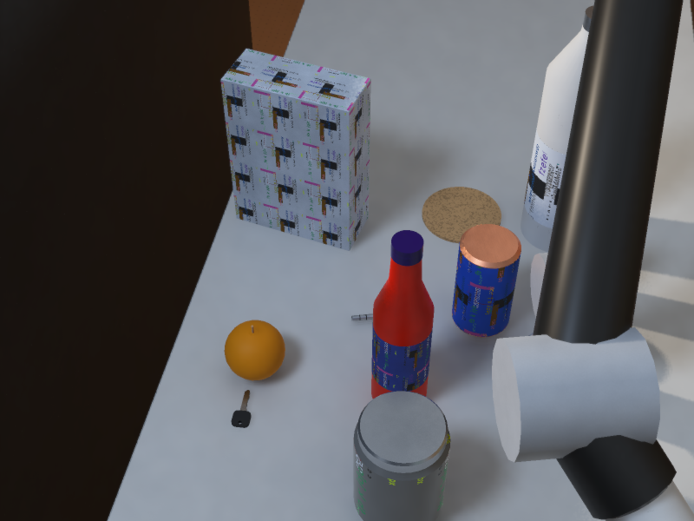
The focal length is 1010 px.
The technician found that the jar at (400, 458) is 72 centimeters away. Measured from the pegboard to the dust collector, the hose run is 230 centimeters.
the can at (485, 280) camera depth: 87 centimeters
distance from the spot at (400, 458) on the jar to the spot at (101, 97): 68 centimeters
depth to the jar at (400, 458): 72 centimeters
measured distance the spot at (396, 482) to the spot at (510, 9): 77 centimeters
